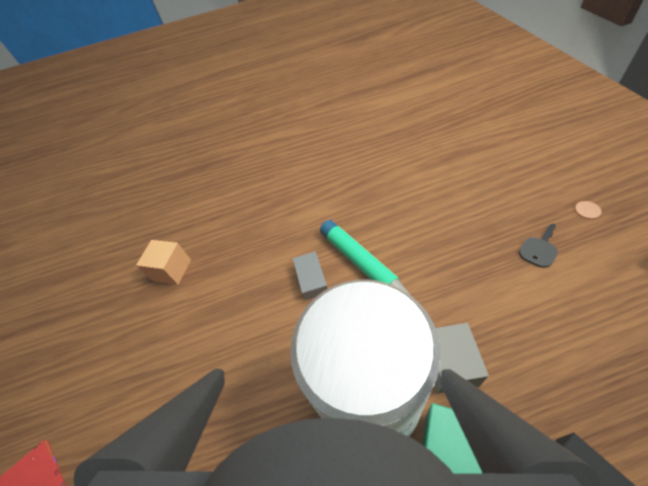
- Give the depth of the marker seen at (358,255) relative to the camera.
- 0.315 meters
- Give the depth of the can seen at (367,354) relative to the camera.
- 0.168 meters
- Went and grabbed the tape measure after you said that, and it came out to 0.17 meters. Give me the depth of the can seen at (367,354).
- 0.17 meters
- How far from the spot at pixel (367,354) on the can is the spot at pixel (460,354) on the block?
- 0.107 meters
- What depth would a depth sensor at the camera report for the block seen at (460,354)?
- 0.244 meters
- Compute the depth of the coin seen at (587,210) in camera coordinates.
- 0.332 meters
